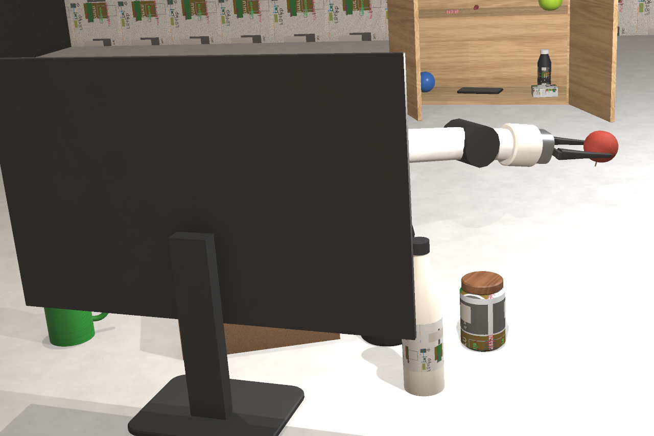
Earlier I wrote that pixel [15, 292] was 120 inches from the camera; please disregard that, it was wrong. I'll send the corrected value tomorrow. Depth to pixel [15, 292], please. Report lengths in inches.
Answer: About 74 inches.
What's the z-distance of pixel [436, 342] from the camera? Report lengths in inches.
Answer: Approximately 53 inches.
